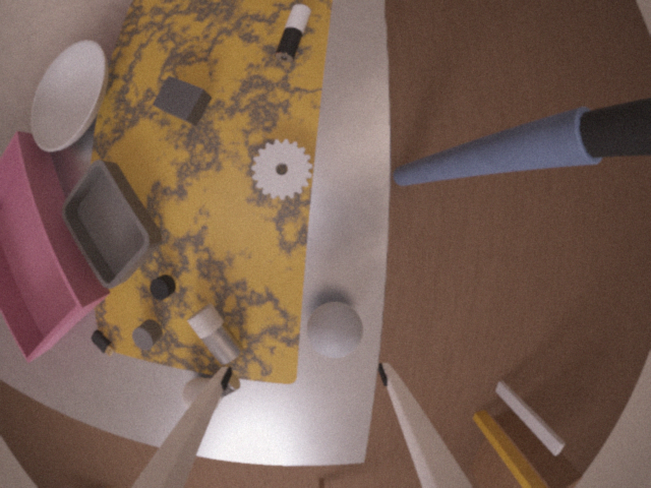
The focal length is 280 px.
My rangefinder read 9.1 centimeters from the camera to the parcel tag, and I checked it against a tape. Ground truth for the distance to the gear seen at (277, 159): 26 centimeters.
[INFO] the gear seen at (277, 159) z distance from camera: 26 centimeters
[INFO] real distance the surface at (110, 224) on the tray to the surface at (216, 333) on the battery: 18.2 centimeters
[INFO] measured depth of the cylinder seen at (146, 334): 26.3 centimeters
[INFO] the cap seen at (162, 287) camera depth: 26.3 centimeters
